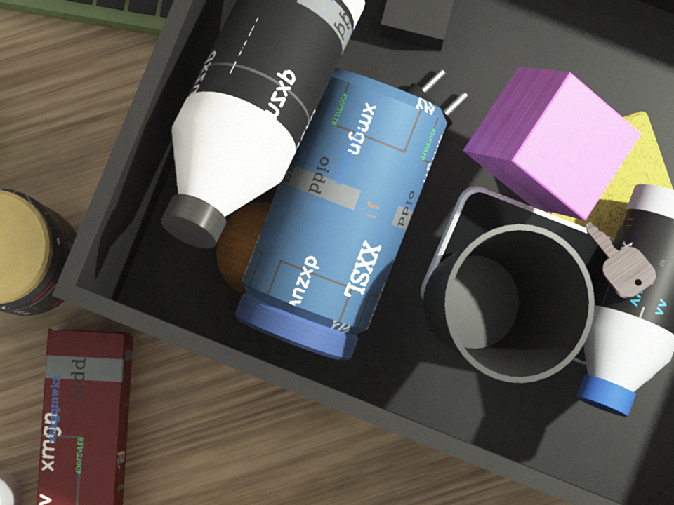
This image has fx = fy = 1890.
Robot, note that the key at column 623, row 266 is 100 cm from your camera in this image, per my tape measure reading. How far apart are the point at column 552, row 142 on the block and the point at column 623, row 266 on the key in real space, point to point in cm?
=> 8.4
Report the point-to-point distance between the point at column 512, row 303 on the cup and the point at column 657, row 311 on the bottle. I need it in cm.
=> 7.8
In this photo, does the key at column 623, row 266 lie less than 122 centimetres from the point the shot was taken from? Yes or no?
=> Yes.
